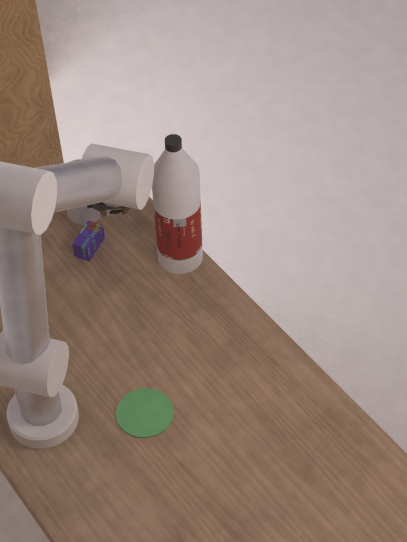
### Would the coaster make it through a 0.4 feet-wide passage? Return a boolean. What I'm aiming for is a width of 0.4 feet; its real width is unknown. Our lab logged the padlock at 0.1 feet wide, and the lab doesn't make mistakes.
True.

